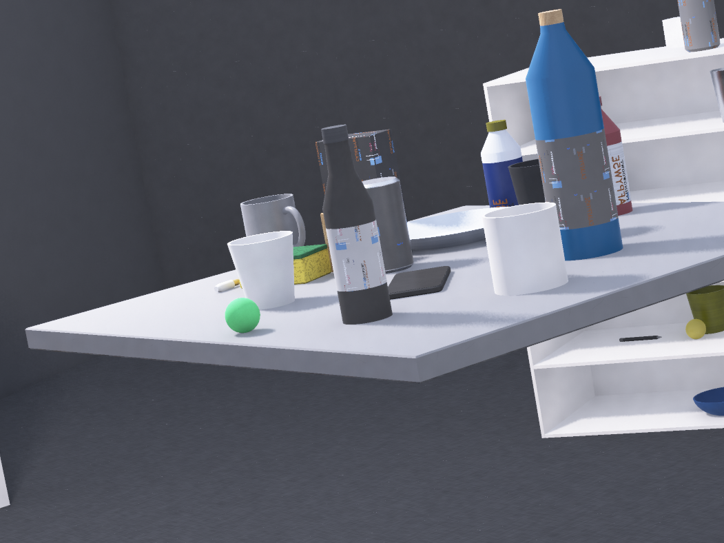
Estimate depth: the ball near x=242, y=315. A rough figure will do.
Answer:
roughly 2.6 m
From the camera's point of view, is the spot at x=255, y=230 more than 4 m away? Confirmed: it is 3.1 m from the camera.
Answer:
no
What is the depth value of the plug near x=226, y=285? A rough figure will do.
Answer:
roughly 3 m
